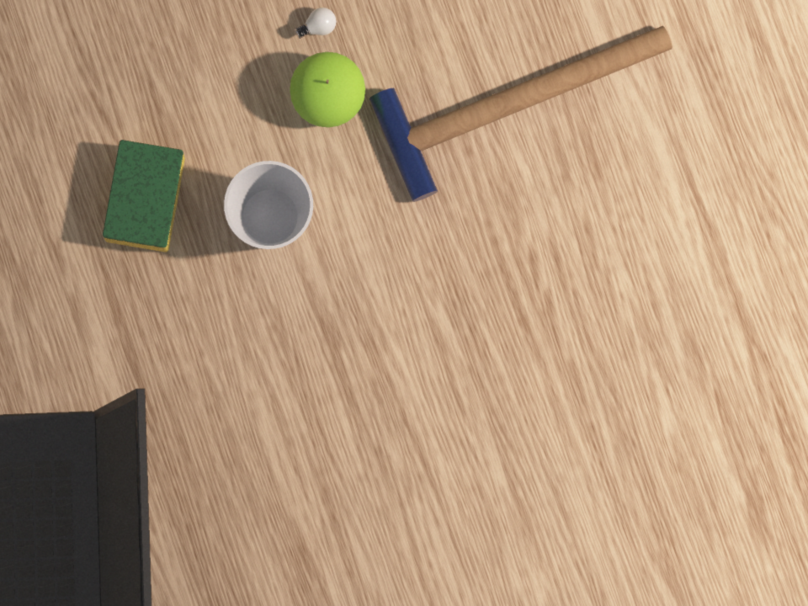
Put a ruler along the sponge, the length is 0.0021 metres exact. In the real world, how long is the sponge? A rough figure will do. I think there's been a mix-up: it looks like 0.1 metres, not 0.0021 metres.
